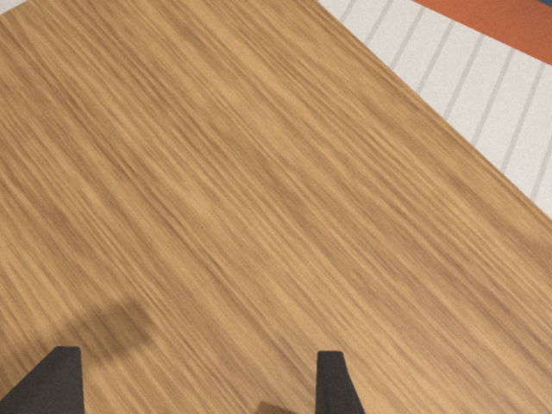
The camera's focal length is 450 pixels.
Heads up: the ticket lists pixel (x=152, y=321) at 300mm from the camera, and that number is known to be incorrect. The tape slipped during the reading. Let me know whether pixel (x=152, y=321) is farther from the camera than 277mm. No
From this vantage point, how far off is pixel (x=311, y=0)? About 291mm
